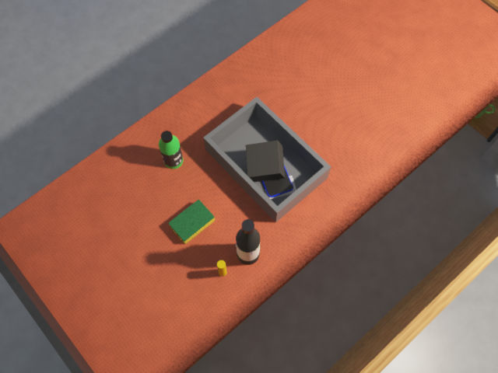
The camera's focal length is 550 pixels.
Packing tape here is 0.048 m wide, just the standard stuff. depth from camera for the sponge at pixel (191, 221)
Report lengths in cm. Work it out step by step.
Real span ≈ 7.3 cm
Edges: (183, 211), (200, 232)
Span in pixels = √((200 - 183)² + (232 - 211)²) = 27 px
Depth = focal length · real span / span in pixels = 550 · 7.3 / 27 = 148.7 cm
